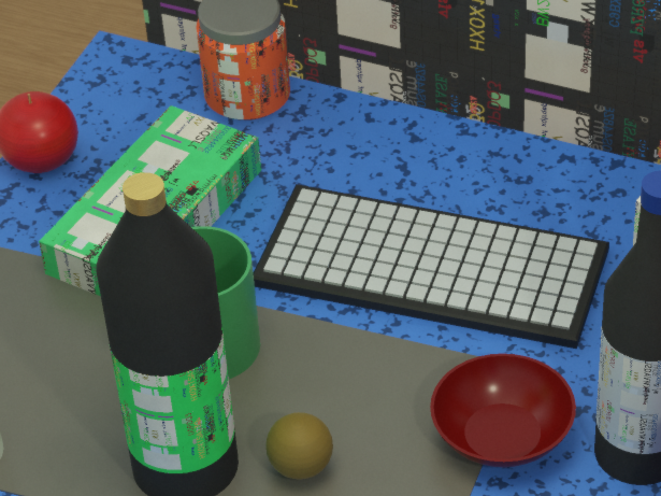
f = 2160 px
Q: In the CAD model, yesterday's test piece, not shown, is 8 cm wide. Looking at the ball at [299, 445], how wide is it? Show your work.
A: Distance ≈ 176.4 cm
Edge pixels: (266, 445), (332, 445)
Size in the image = 332 − 266 = 66 px
Physical size = distance × size in the image / focal length = 176.4 × 66 / 2160 = 5.4 cm
